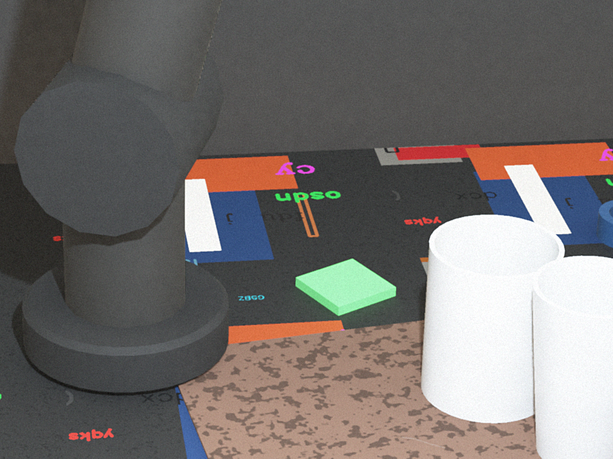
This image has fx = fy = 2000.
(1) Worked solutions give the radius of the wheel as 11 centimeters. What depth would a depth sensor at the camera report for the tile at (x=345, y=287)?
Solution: 138.8 centimeters.
